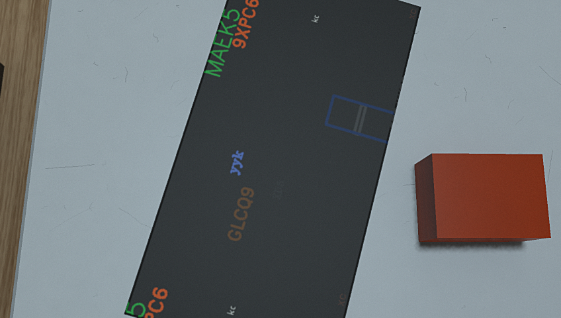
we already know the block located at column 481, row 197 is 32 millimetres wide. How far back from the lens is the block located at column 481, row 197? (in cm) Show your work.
Physical size ≈ 3.2 cm (as stated)
Edges: (482, 154), (482, 241)
Apparent size = 241 - 154 = 87 px
Focal length ≈ 580 px
Distance = focal length * physical size / apparent size = 580 * 3.2 / 87 = 21.3 cm
